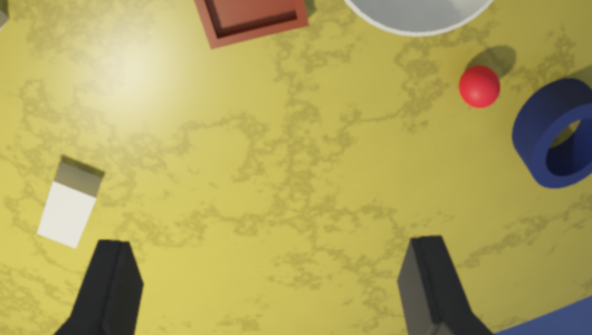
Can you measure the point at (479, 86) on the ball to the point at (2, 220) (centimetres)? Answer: 54.3 centimeters.
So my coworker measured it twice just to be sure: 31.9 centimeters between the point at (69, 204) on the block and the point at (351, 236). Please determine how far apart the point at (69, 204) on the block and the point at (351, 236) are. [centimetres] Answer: 31.9 centimeters.
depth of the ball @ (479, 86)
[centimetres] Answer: 39.8 centimeters.
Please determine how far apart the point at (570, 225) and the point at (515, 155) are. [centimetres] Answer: 19.8 centimeters.
